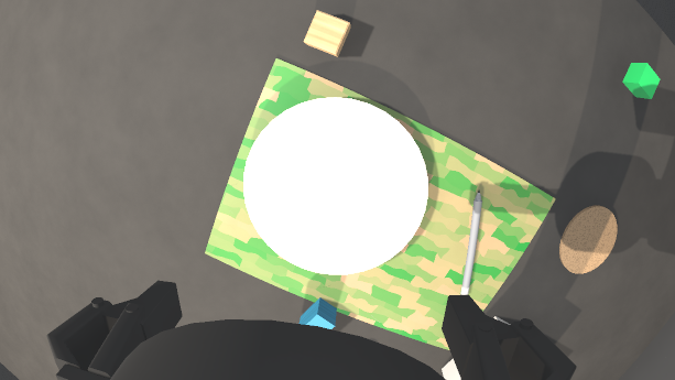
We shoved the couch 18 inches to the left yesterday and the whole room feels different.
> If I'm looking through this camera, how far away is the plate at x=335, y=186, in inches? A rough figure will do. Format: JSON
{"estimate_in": 13}
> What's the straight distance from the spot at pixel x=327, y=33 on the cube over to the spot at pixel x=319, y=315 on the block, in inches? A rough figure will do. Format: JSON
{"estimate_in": 11}
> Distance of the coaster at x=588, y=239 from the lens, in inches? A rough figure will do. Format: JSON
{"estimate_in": 13}
